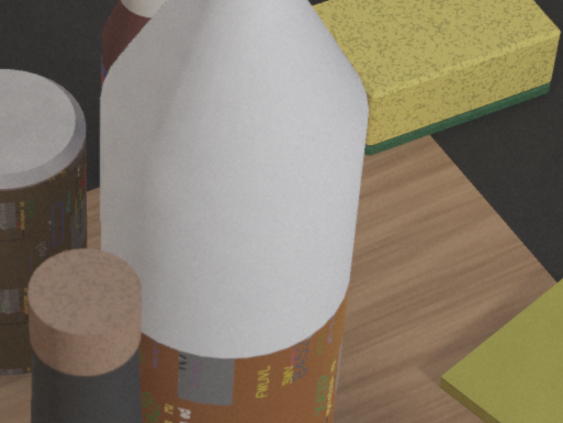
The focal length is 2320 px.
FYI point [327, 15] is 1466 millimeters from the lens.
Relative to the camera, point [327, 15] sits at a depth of 1466 millimeters.
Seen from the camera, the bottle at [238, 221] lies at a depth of 1003 millimeters.
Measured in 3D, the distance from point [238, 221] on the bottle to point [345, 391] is 347 millimeters.
